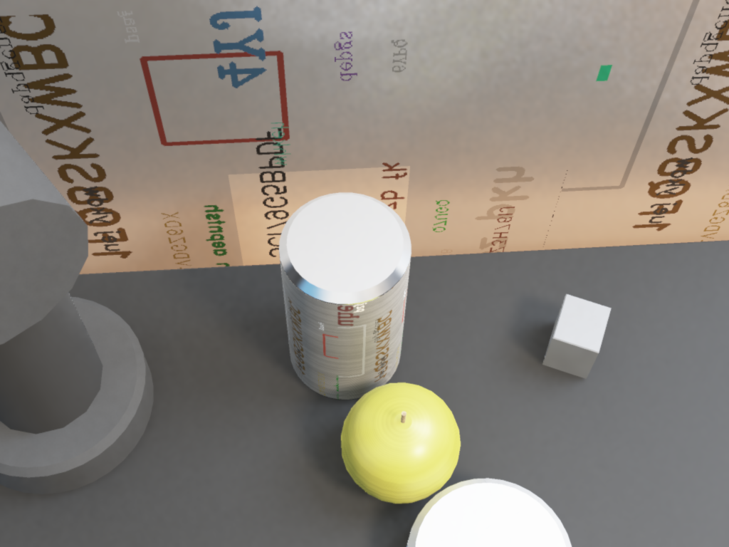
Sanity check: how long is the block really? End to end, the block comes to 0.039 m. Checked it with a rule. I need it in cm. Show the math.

Actual size = 3.9 cm (given)
There's nothing to calculate: the length is 3.9 cm.
